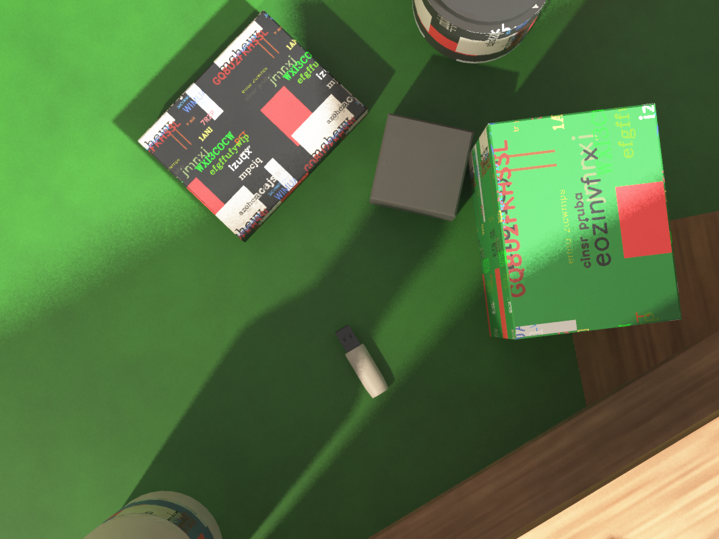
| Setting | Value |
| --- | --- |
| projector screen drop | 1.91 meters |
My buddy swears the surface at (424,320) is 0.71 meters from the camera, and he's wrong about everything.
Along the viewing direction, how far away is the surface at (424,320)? 0.99 meters.
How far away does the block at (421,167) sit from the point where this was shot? 0.95 meters.
